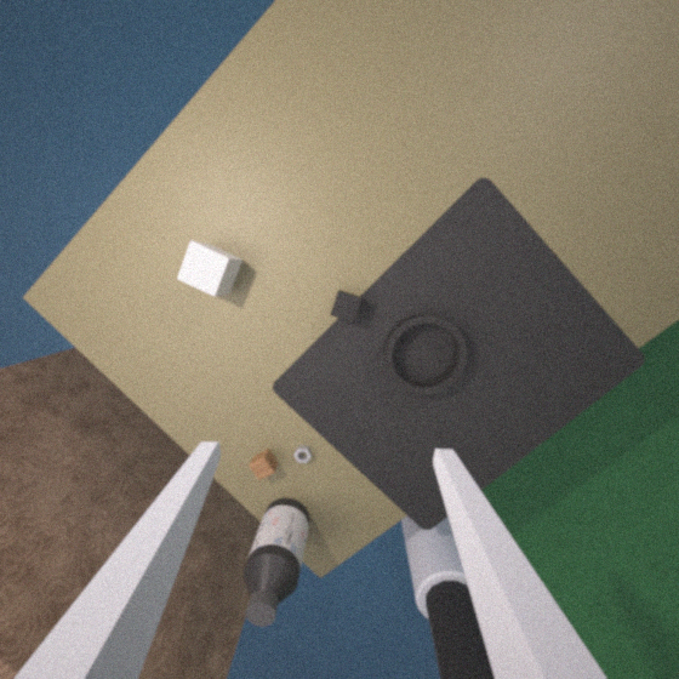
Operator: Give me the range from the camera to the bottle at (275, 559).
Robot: 14 in.
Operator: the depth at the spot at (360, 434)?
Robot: 16.7 in.
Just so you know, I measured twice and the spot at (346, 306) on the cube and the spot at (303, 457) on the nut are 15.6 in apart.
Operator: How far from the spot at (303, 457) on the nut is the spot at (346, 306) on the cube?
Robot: 15.6 in.
